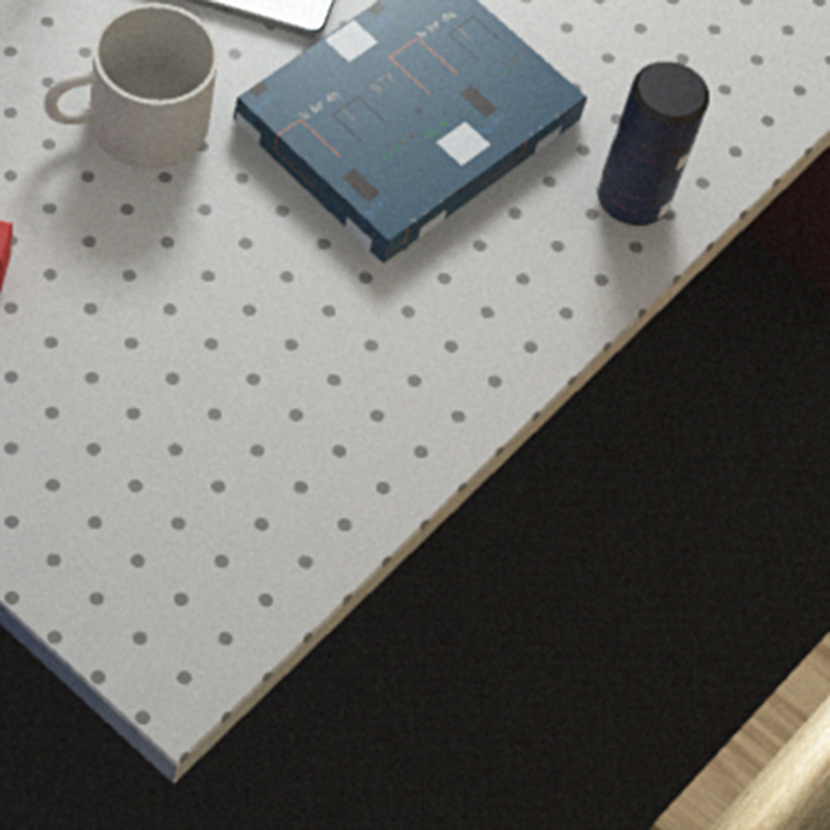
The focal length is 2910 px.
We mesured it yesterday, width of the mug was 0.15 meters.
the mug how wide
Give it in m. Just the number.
0.15
